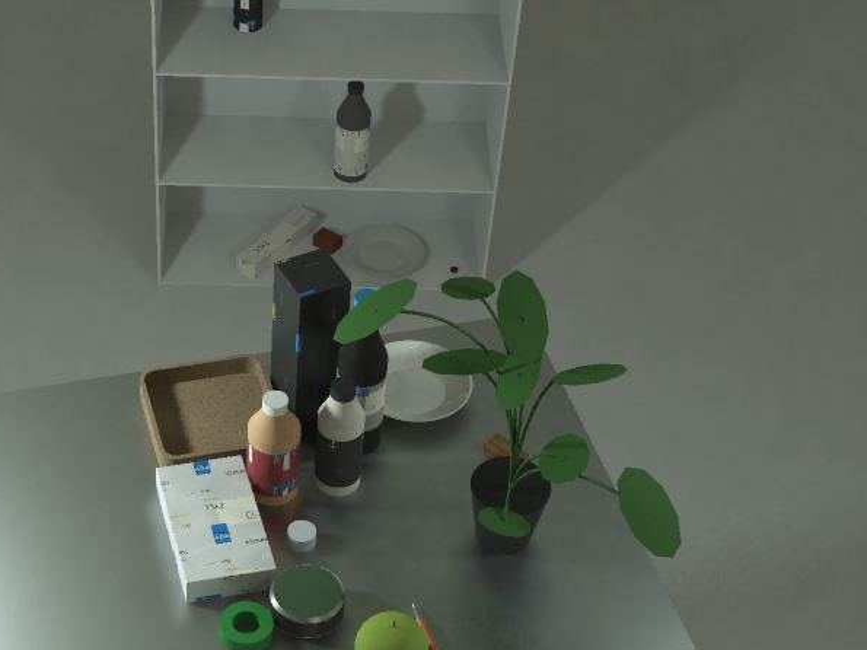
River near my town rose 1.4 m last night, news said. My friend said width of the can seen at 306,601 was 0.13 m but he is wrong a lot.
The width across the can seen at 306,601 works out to 0.08 m.
